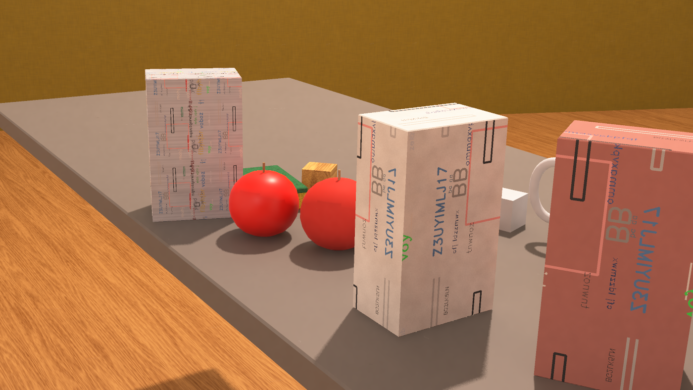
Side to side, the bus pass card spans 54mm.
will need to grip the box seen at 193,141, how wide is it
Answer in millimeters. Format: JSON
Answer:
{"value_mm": 98}
